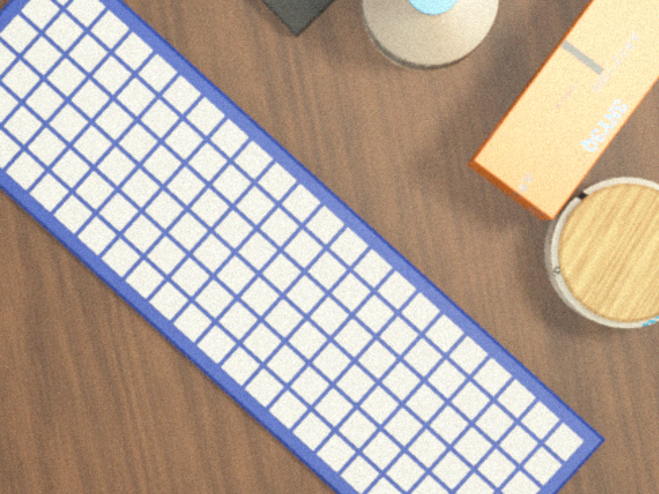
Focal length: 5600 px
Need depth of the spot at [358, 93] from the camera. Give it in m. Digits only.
3.31
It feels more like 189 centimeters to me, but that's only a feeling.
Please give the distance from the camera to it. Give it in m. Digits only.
3.31
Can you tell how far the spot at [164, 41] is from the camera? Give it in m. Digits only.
3.3
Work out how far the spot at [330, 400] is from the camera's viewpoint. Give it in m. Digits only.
3.29
